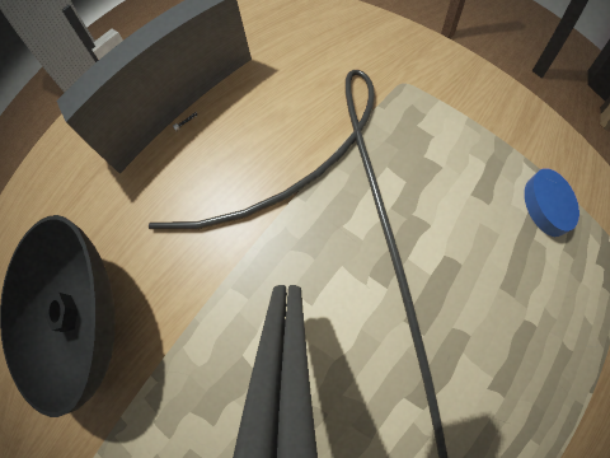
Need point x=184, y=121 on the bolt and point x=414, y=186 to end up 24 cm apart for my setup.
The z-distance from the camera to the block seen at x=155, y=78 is 16.4 cm.
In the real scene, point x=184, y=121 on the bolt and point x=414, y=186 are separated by 17.9 cm, point to point.
